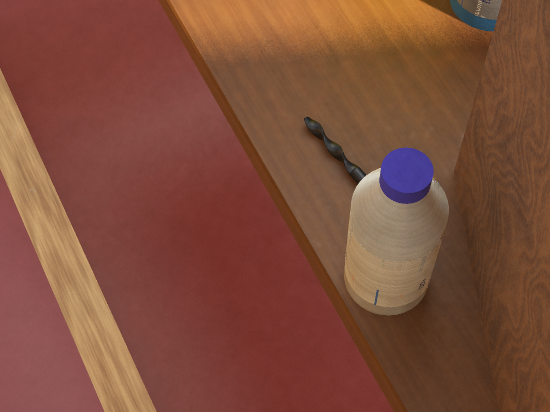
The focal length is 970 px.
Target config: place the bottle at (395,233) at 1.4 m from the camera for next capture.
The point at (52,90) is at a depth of 1.873 m.
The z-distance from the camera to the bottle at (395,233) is 0.574 m.
